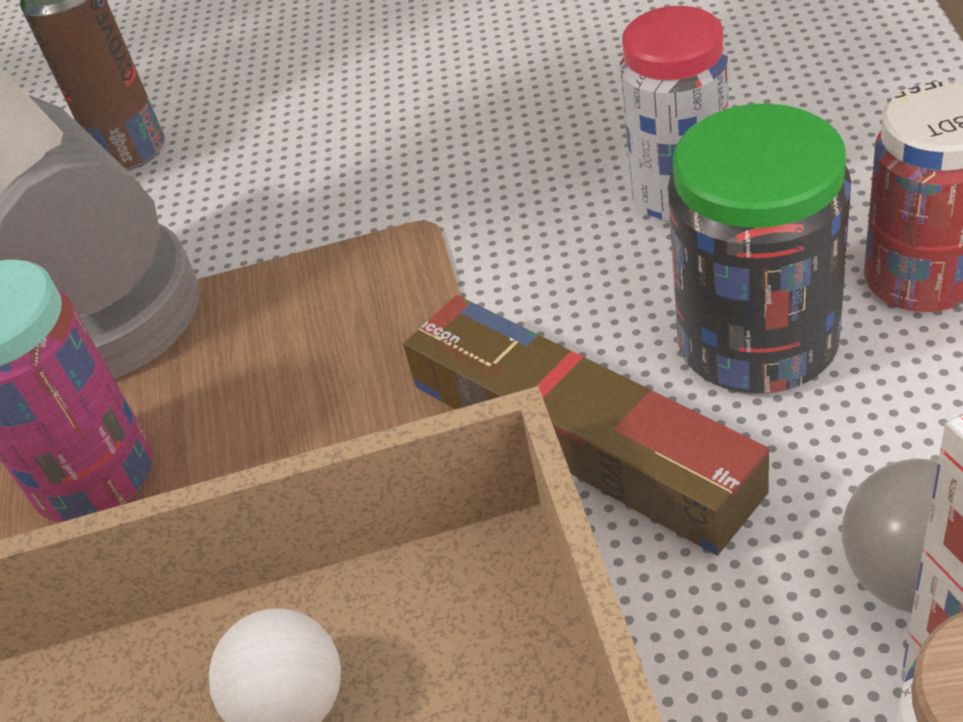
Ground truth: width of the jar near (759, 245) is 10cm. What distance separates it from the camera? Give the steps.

Physical span = 10.0 cm (from the question)
Edges: (671, 242), (846, 254)
Span in the image = sqrt((846 - 671)^2 + (254 - 242)^2) = 175 px
Focal length ≈ 1220 px
Distance from the camera = focal length * physical span / span in the image = 1220 * 10.0 / 175 = 69.7 cm
